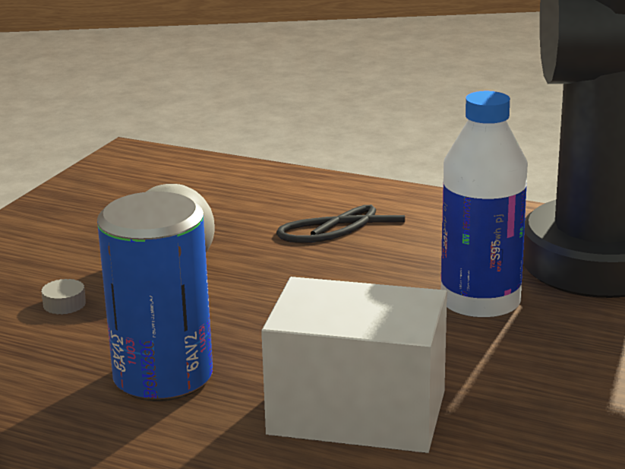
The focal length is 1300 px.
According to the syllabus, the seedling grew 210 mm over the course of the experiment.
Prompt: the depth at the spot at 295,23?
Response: 4058 mm

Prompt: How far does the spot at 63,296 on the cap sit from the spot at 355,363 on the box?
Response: 275 mm

